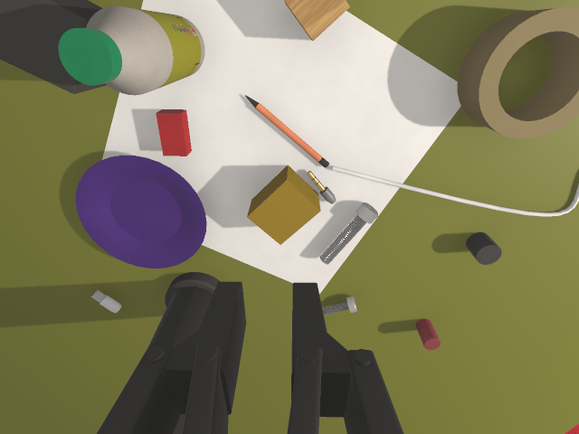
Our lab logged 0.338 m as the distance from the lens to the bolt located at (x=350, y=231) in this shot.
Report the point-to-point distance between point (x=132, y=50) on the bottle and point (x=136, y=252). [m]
0.244 m
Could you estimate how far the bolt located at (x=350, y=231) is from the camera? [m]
0.338 m
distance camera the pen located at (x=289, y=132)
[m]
0.299 m
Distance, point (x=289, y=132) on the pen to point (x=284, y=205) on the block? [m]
0.066 m
